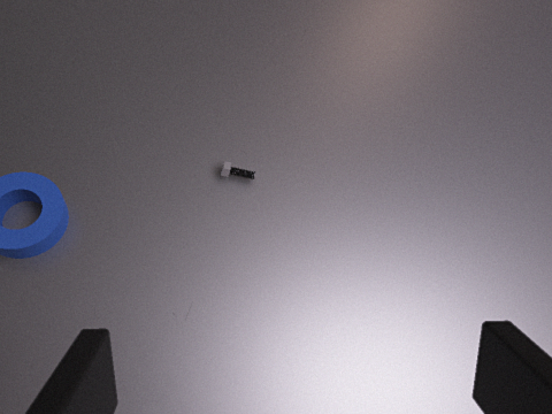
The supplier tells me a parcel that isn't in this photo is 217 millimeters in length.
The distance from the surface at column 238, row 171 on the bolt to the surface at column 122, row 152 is 99 millimeters.
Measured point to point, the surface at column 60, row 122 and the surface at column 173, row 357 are 216 millimeters apart.
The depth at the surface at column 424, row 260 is 374 millimeters.
